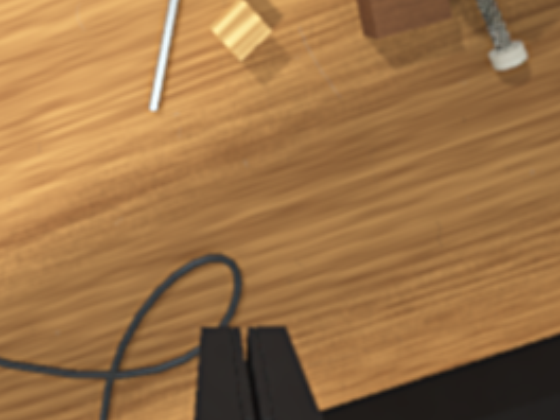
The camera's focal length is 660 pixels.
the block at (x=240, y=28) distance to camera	36 cm.
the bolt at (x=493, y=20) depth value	40 cm.
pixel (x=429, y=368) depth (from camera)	49 cm.
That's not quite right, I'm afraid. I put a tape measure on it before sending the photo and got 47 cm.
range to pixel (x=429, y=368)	47 cm.
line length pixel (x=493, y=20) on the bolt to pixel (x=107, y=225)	26 cm.
